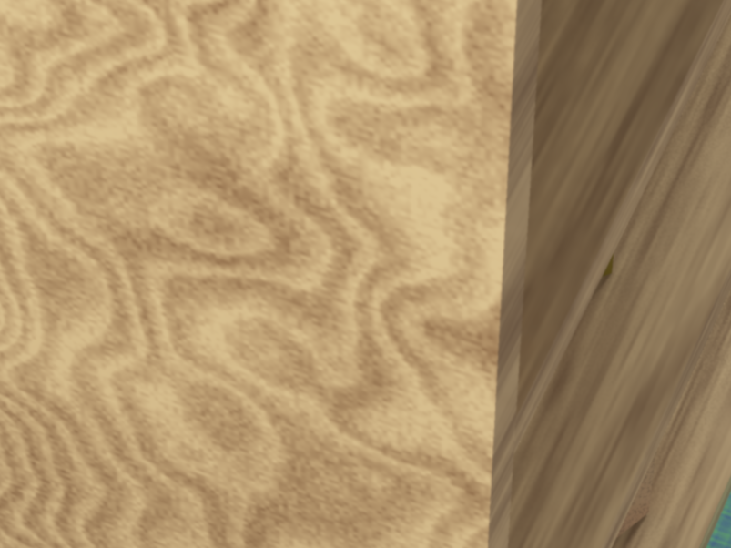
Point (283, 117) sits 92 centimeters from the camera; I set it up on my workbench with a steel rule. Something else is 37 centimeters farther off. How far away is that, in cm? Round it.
129 centimeters
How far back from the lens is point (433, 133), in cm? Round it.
~90 centimeters
